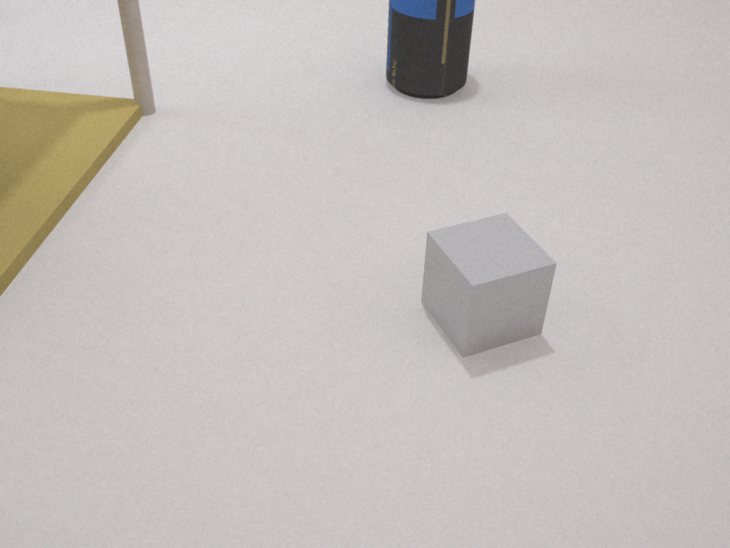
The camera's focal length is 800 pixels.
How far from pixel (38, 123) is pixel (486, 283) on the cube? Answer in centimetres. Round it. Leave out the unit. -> 37
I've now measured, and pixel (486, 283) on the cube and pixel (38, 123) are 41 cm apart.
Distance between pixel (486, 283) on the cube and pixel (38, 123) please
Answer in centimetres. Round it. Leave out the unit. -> 41
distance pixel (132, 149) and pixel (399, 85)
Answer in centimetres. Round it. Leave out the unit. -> 24
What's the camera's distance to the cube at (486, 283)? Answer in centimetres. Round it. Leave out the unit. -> 43
